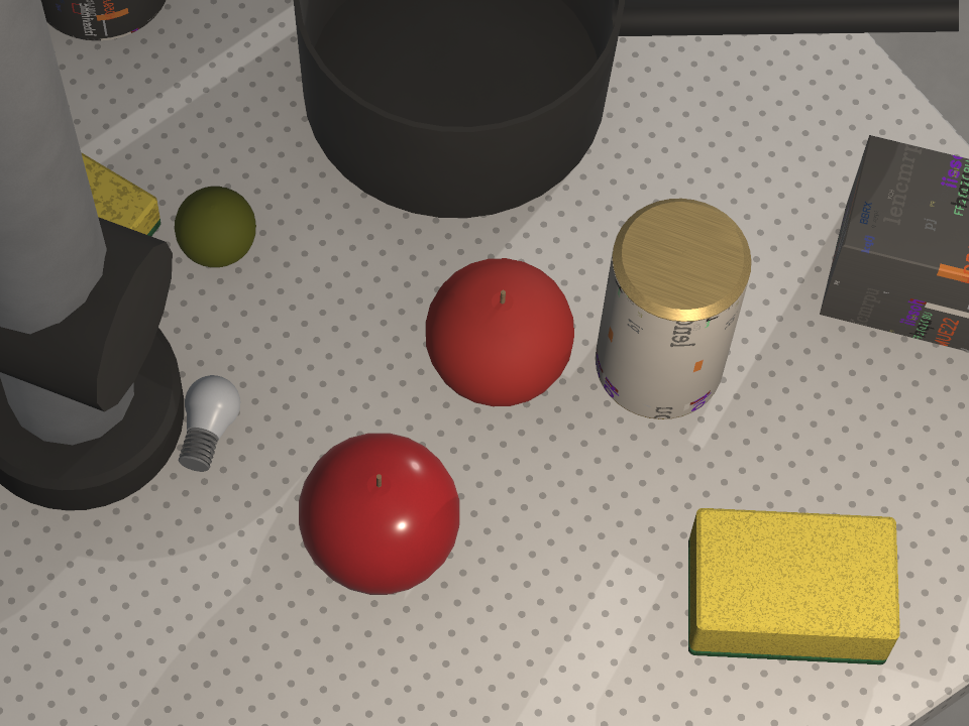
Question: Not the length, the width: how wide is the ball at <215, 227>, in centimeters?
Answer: Around 4 centimeters.

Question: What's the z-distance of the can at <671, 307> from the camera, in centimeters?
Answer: Around 124 centimeters.

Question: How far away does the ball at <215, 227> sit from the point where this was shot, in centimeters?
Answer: Around 136 centimeters.

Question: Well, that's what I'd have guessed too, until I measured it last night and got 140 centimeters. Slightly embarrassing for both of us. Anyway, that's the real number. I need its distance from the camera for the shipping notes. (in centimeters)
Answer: 140 centimeters.

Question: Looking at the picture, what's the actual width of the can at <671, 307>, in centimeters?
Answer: Around 7 centimeters.

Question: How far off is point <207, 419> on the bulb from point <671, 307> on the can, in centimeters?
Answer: Around 25 centimeters.

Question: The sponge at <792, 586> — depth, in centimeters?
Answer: Around 131 centimeters.

